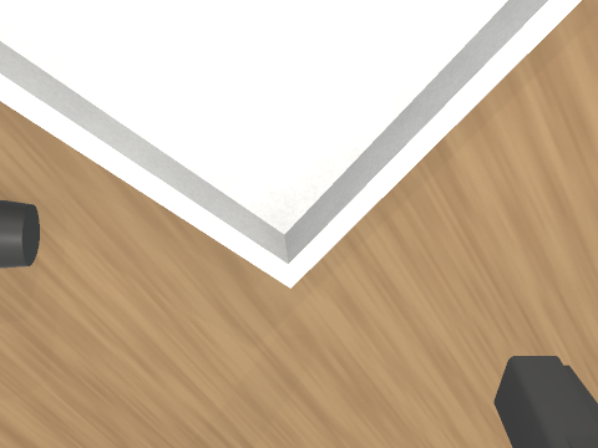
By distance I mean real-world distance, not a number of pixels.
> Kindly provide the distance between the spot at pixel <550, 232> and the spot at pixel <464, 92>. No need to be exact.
~5 cm
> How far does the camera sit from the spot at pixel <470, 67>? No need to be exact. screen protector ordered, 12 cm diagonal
I'd say 12 cm.
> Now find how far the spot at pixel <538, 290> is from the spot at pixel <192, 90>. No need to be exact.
Roughly 10 cm in a straight line.
